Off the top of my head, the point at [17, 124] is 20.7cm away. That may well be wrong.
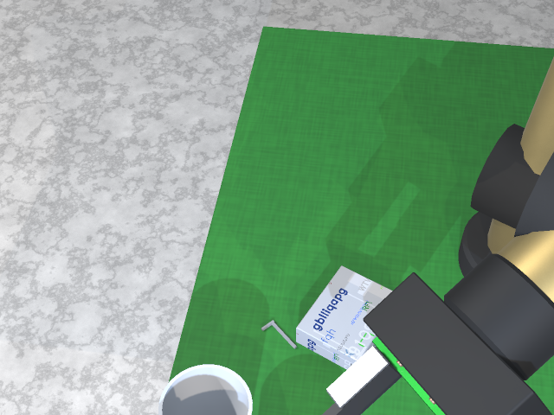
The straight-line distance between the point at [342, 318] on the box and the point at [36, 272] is 112cm.
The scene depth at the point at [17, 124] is 200.5cm.
